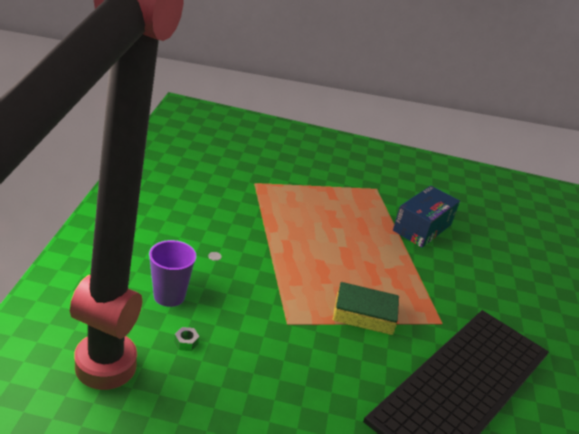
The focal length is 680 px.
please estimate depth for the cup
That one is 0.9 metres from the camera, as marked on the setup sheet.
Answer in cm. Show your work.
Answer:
Depth: about 90.0 cm (your figure)
There's nothing to calculate: the depth is 90.0 cm.
